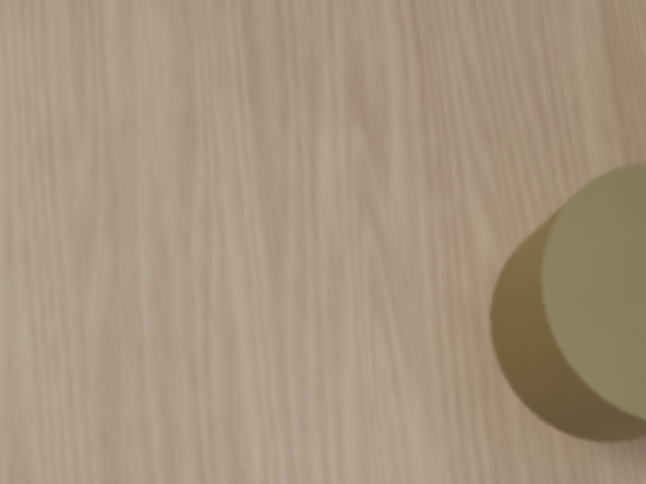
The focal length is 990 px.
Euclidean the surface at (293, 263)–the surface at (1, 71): 79 millimeters.
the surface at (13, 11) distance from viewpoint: 239 millimeters.
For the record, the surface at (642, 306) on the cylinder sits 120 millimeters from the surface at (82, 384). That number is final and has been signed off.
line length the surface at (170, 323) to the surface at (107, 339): 14 millimeters.
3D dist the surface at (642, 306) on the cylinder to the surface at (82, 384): 120 millimeters.
